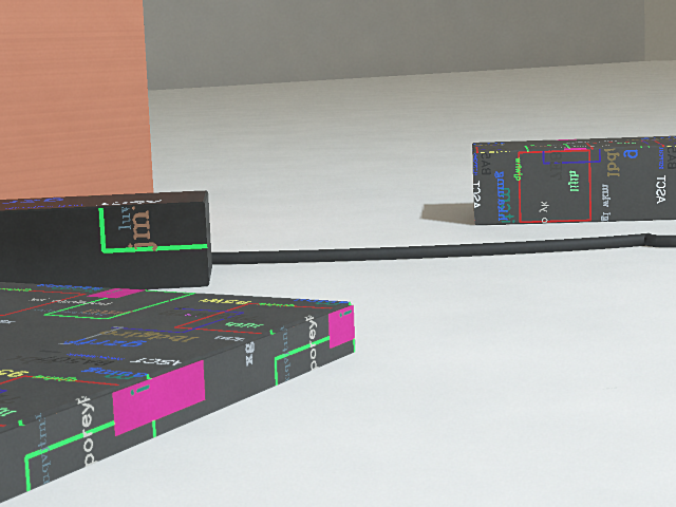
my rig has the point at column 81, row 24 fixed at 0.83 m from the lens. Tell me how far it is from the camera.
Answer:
The stated value is 0.83 m.
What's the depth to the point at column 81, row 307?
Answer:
The depth is 0.462 m.
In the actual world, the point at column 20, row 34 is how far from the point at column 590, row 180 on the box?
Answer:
It comes to 0.321 m.
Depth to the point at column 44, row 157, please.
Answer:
The depth is 0.816 m.
